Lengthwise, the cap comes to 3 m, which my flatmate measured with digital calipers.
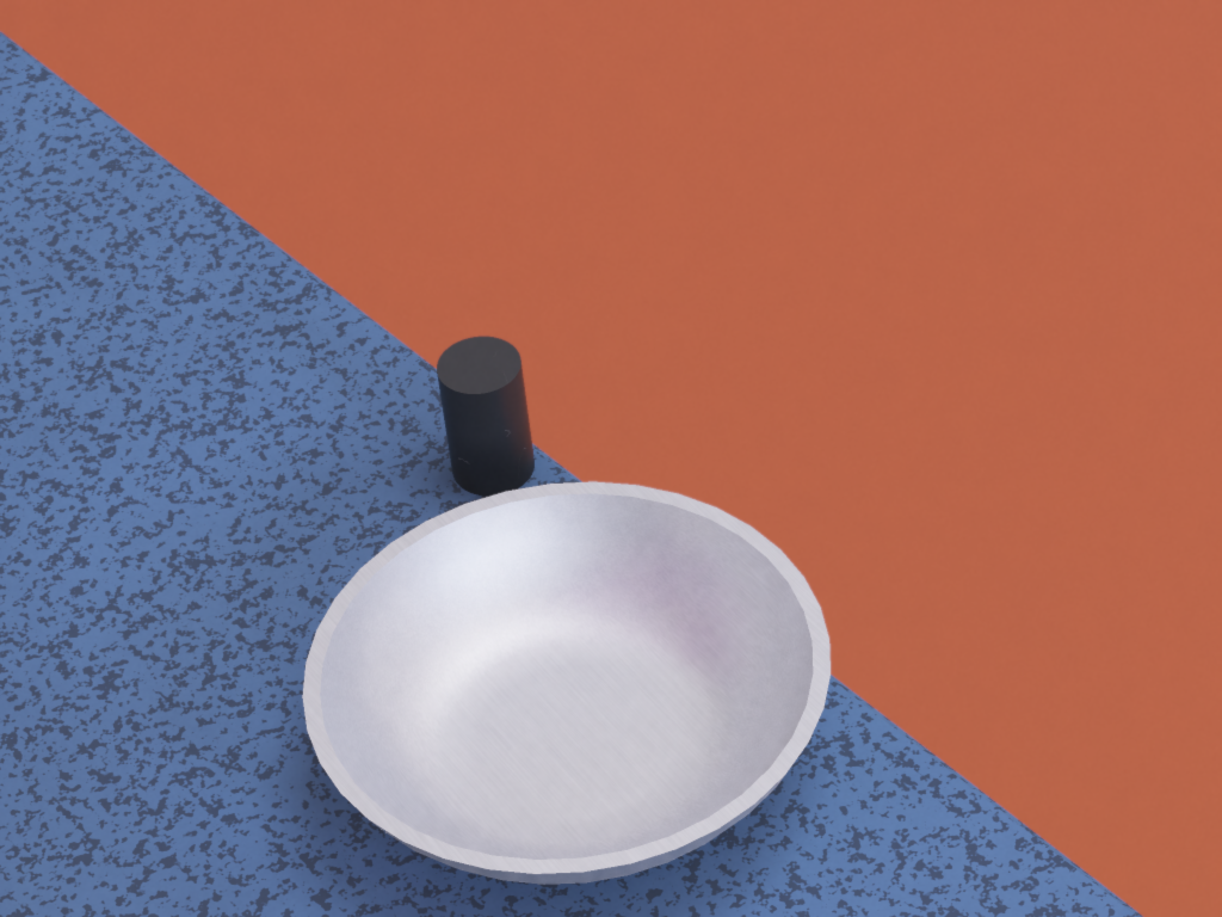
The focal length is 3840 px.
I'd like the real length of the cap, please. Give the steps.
3 m can't be right, so I'll go by the picture.
Distance ≈ 72.1 cm
Opposite edges: (474, 336), (497, 494)
Size in pixels = √((497 − 474)² + (494 − 336)²) = 160 px
True size = distance × size in pixels / focal length = 72.1 × 160 / 3840 = 3.0 cm
